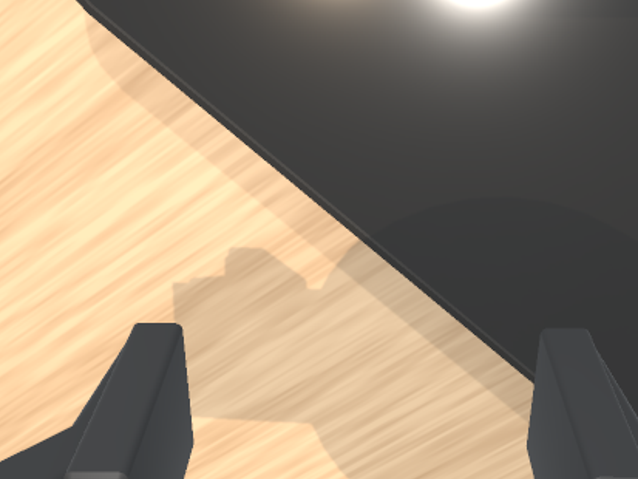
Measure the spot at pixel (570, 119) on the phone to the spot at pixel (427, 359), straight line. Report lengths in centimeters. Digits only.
4.6

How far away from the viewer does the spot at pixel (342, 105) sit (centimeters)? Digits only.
12.1

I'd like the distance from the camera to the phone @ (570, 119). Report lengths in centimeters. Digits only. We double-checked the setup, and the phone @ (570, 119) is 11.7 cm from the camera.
11.7

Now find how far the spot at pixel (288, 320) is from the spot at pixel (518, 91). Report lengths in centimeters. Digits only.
5.3

